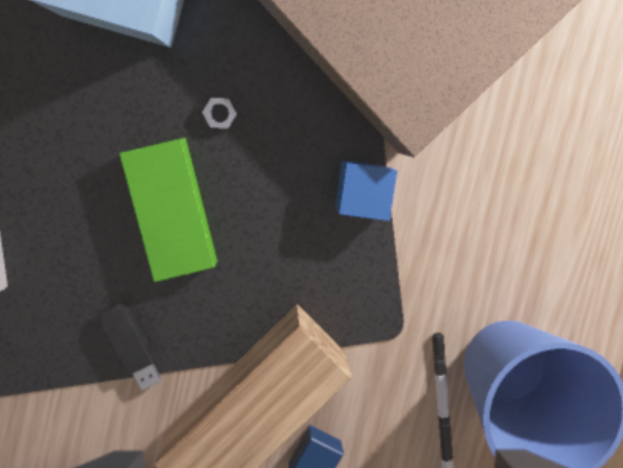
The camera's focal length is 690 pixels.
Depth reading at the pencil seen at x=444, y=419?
Around 41.7 cm

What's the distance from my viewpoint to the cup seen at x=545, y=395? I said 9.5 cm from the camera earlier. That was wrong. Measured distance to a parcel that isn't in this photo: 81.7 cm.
Around 40.9 cm

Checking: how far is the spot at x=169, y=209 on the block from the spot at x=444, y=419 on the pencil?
Around 20.4 cm

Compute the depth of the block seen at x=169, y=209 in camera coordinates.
Around 37.4 cm

